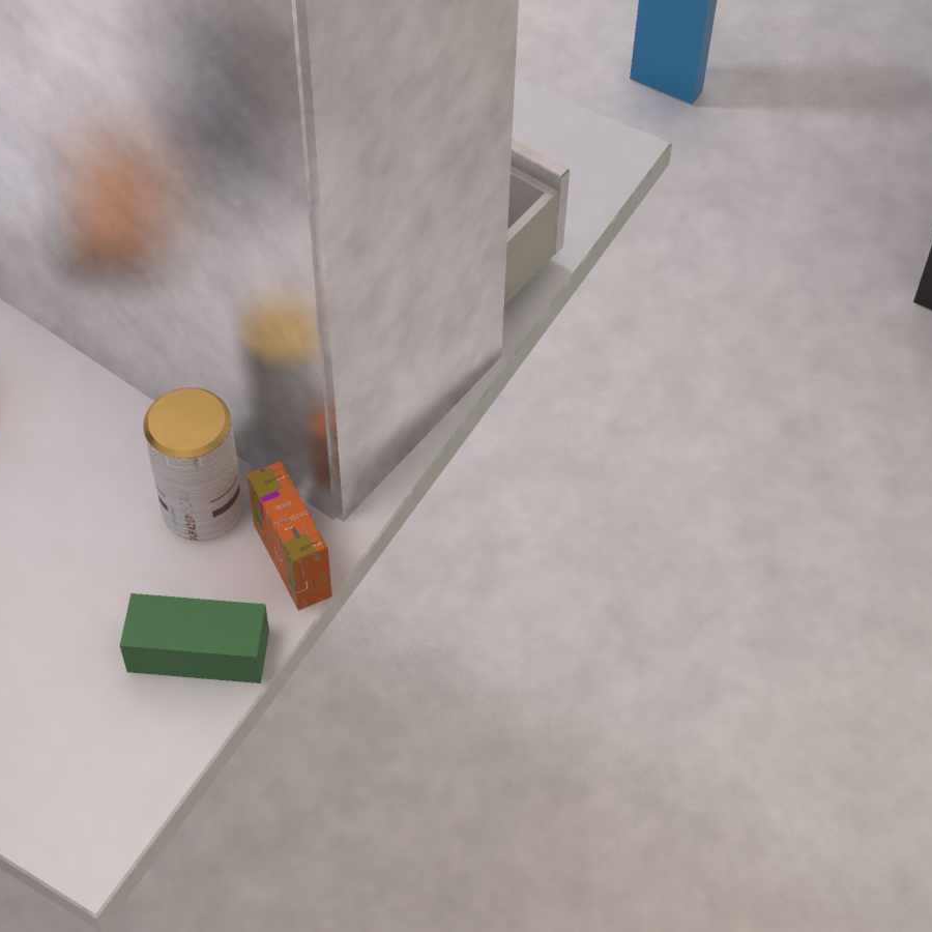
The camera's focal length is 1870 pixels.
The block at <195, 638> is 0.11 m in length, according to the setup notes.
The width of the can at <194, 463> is 0.07 m.
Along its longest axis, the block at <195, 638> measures 0.11 m.
